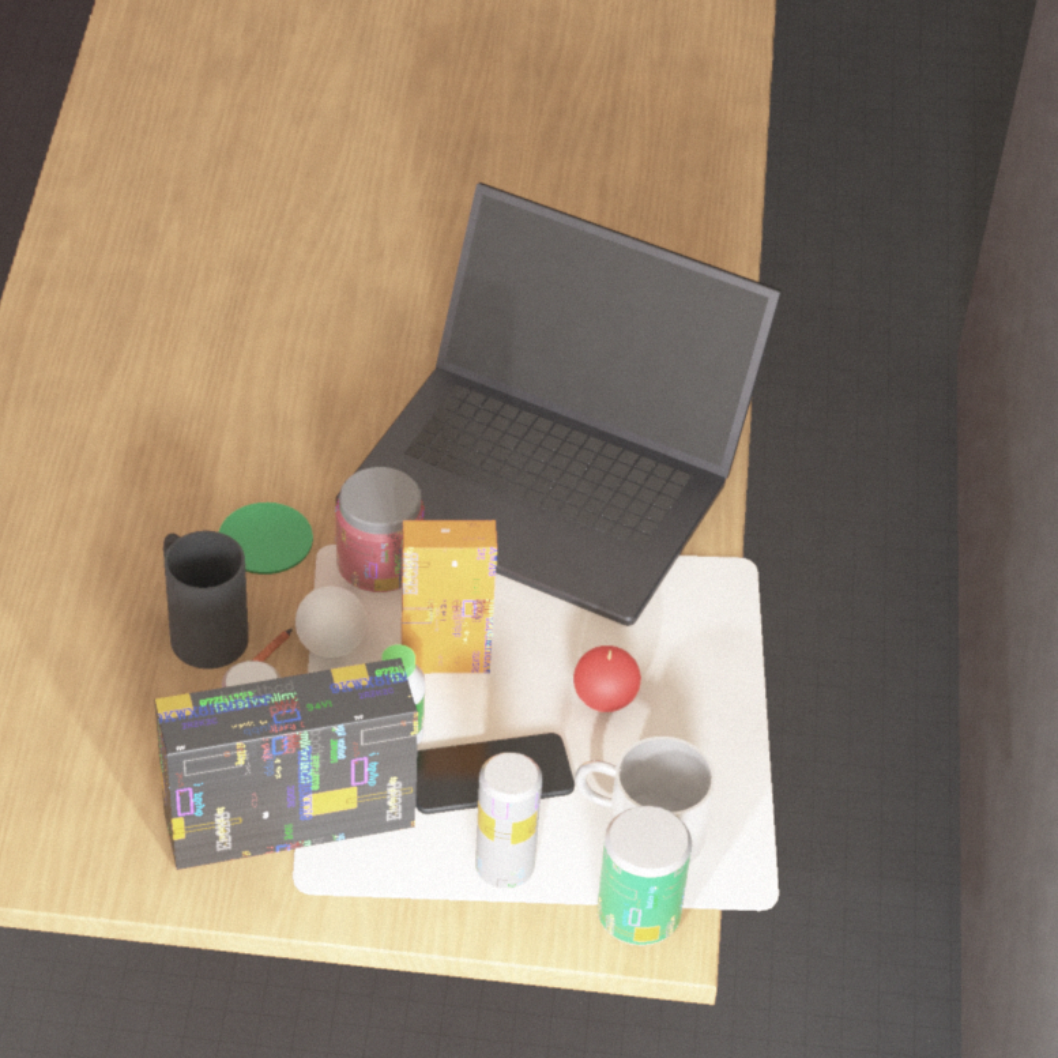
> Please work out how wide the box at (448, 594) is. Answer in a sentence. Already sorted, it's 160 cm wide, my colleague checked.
160 cm can't be right. It looks like about 8 cm.
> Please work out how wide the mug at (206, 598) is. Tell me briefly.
7 cm, roughly.
